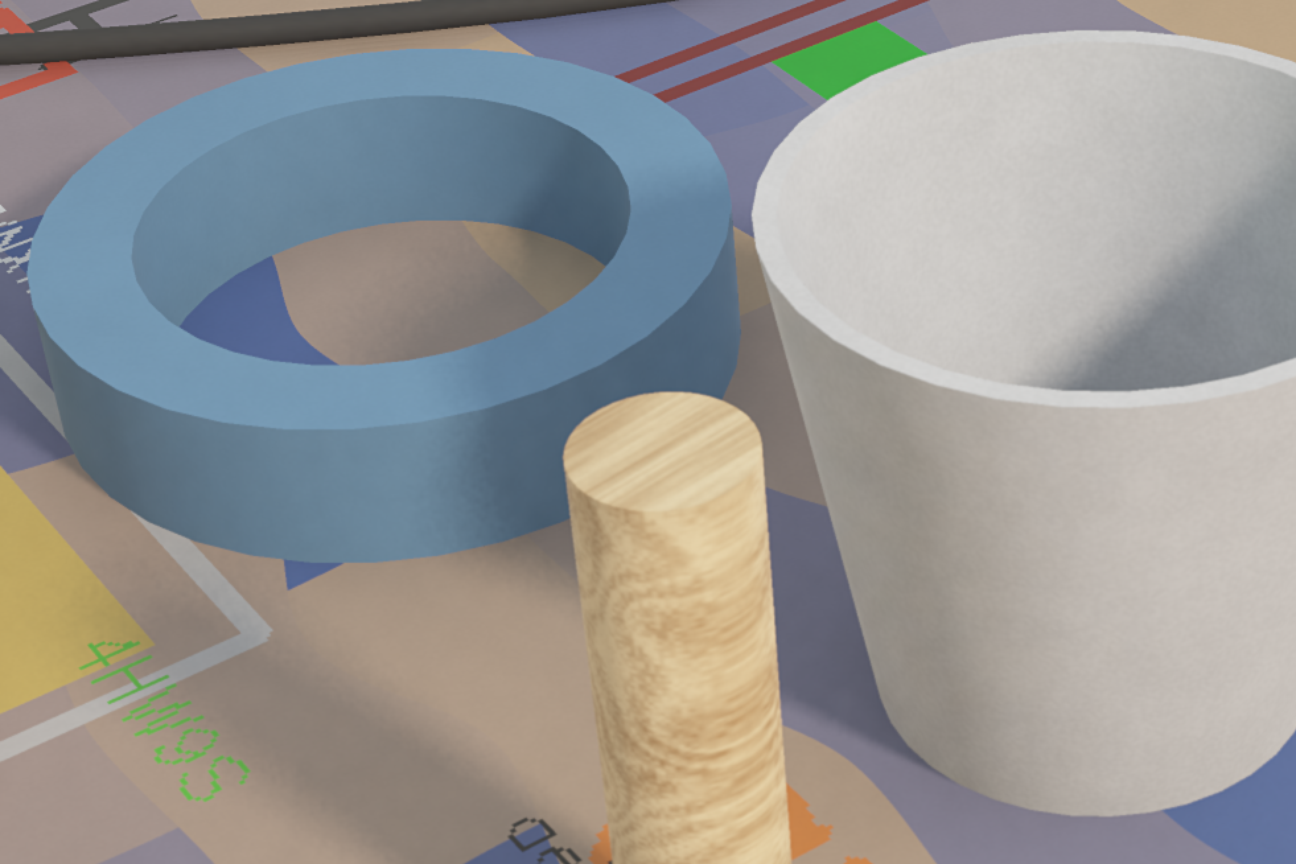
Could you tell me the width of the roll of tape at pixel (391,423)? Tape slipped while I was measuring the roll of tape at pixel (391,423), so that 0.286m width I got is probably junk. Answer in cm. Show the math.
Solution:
Depth ≈ 45.7 cm
Edge pixels: (48, 366), (734, 245)
Size in the image = √((734 - 48)² + (366 - 245)²) = 697 px
Focal length ≈ 3070 px
Physical size = depth × size in the image / focal length = 45.7 × 697 / 3070 = 10.4 cm
